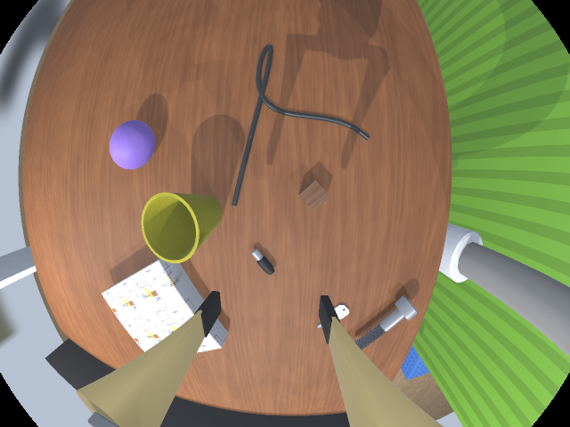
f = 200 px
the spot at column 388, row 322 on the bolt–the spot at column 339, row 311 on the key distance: 0.08 m
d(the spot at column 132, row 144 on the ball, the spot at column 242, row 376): 0.433 m
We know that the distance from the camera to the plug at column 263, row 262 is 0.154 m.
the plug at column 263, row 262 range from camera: 0.154 m
